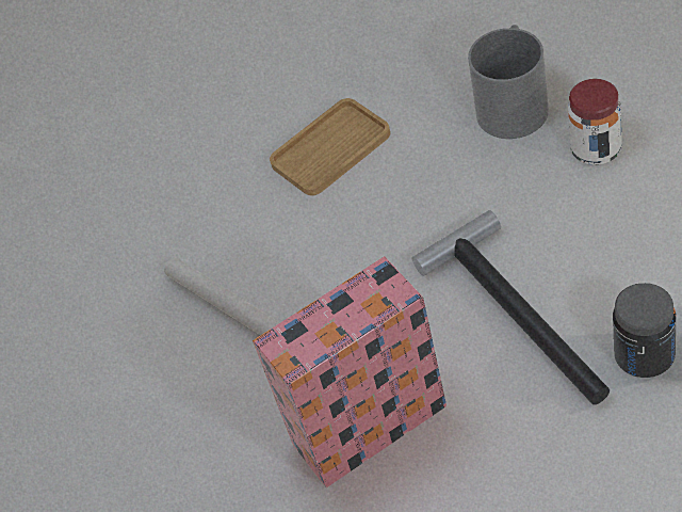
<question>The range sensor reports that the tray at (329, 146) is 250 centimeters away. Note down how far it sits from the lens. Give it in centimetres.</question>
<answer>250 centimetres</answer>
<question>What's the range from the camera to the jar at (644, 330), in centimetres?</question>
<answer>around 201 centimetres</answer>
